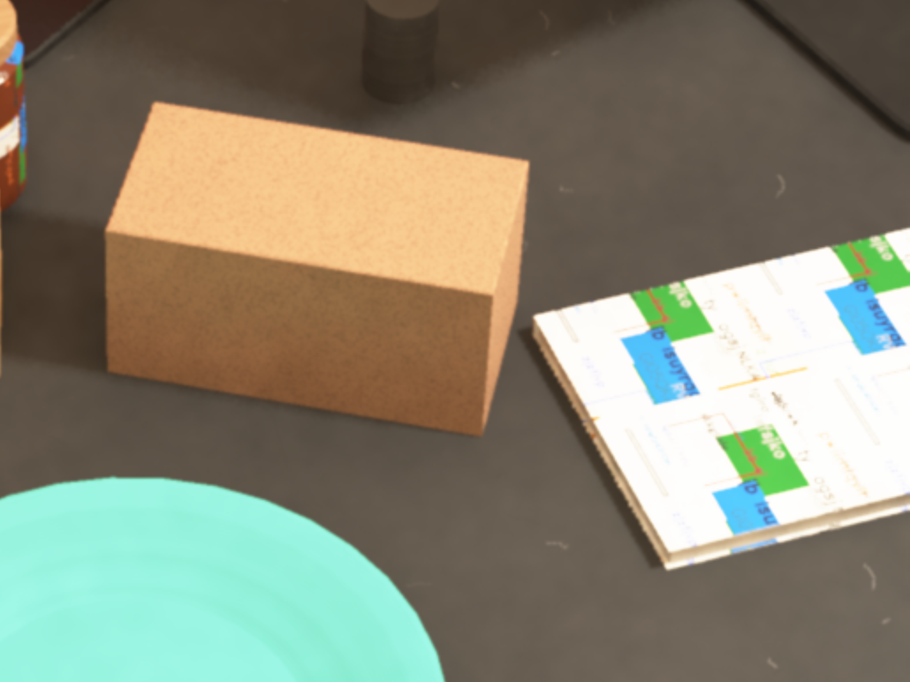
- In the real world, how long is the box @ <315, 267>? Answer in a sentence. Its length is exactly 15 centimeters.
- Along its longest axis, the box @ <315, 267> measures 15 centimeters.
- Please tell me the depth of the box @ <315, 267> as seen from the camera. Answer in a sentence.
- In camera coordinates, the box @ <315, 267> has a depth of 134 centimeters.
